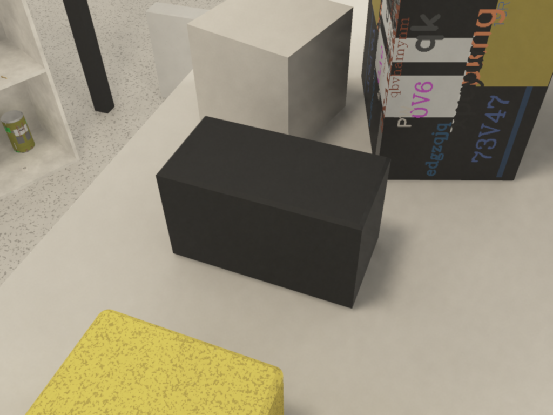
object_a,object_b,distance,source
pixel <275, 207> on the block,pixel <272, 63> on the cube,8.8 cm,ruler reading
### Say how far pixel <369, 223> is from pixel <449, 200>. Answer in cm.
8 cm

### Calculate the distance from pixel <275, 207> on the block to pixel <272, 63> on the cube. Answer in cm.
8.8 cm

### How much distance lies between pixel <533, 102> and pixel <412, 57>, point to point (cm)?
Straight line: 6 cm.

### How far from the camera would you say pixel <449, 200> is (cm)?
Depth: 27.3 cm.

